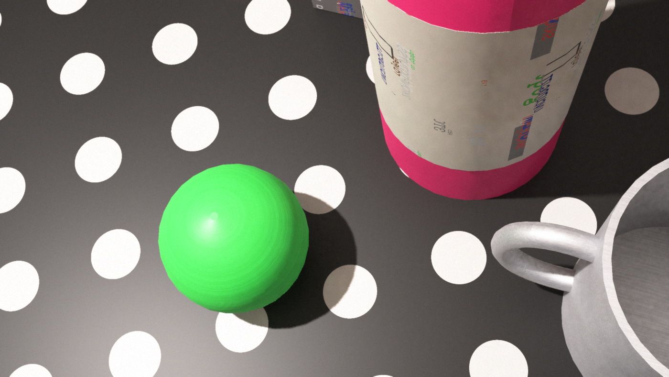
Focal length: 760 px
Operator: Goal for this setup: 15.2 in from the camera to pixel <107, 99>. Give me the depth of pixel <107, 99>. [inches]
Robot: 16.3
